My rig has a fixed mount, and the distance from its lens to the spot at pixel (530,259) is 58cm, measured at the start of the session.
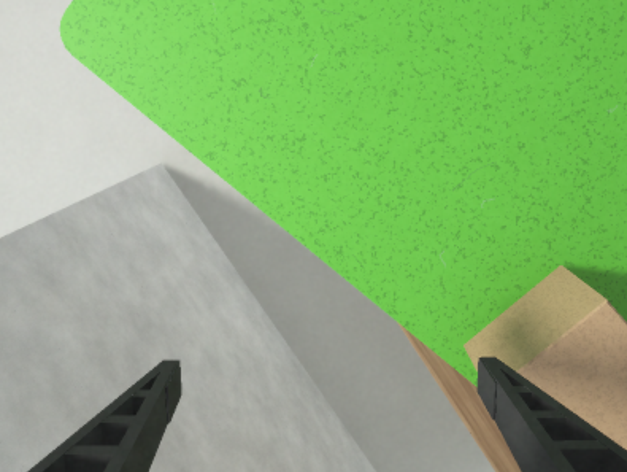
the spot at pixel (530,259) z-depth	58cm.
